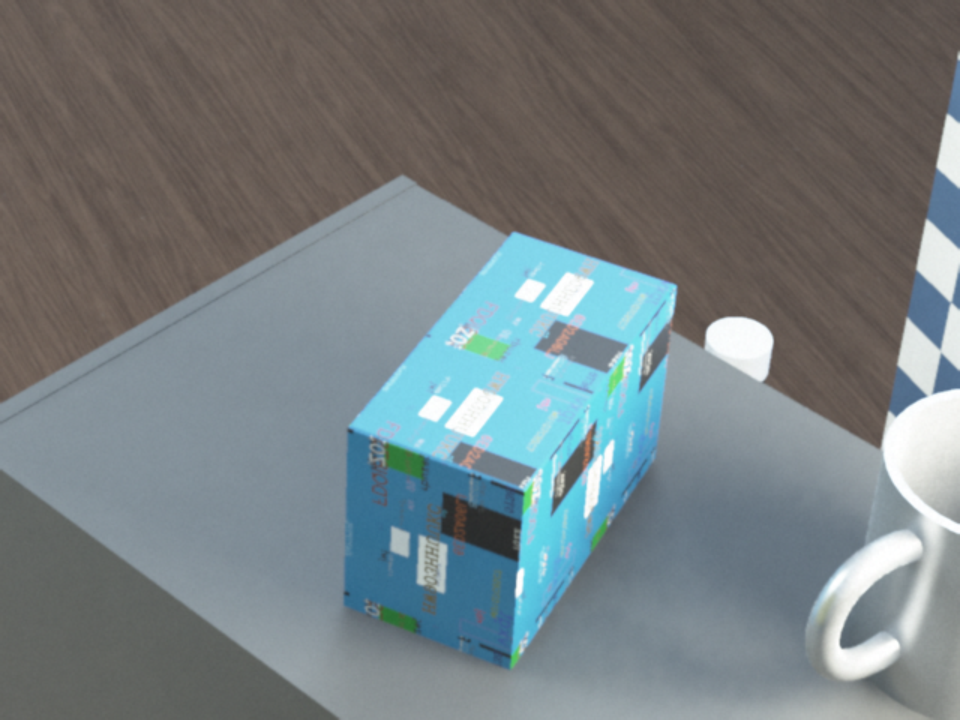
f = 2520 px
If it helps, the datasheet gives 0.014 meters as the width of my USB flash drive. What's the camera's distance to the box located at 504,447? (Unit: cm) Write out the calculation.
Real span ~ 14.0 cm
Edge pixels: (381, 619), (621, 267)
Span in the image = sqrt((621 - 381)**2 + (619 - 267)**2) = 426 px
Distance from the camera = focal length * real span / span in the image = 2520 * 14.0 / 426 = 82.8 cm
